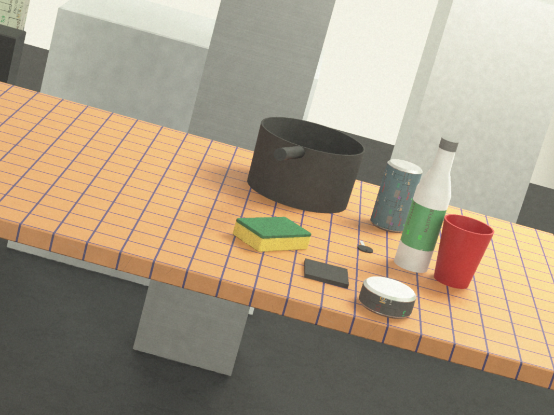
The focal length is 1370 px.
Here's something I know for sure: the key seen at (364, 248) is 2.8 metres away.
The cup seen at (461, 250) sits 2.69 metres from the camera.
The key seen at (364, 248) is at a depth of 2.8 metres.
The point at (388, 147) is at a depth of 8.11 metres.
